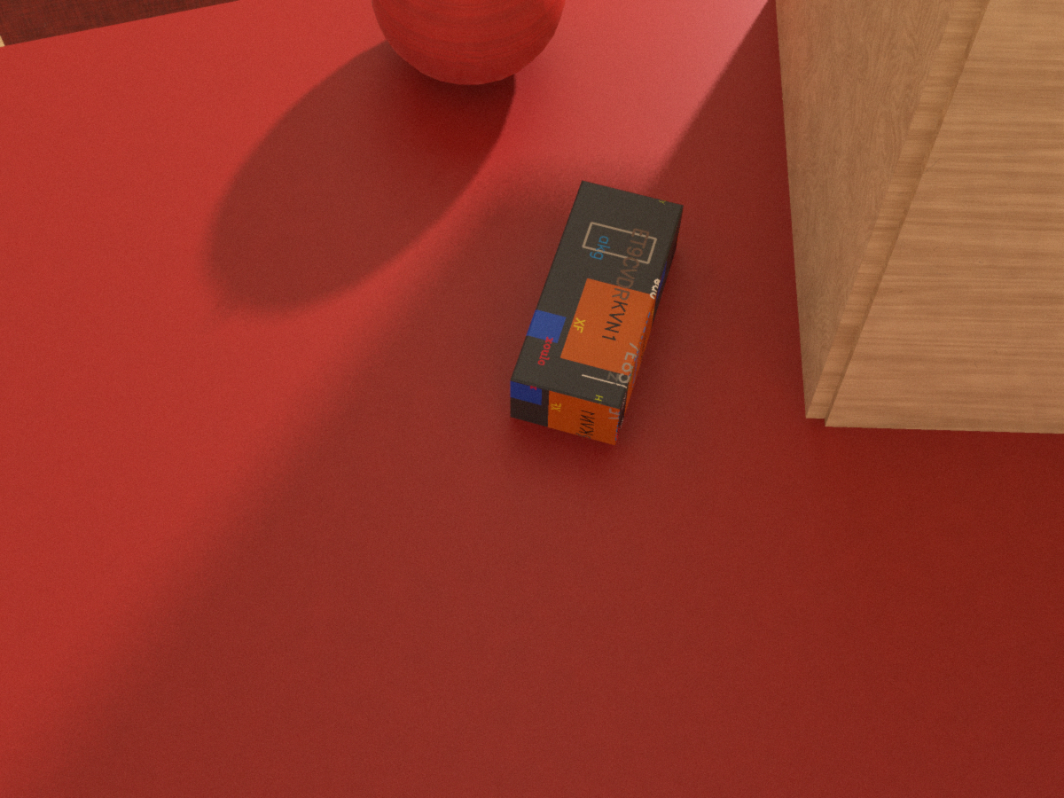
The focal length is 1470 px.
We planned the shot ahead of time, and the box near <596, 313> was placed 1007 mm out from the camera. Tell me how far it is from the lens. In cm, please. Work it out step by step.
Depth ~ 100.7 cm (from the question)
So the depth is 100.7 cm.
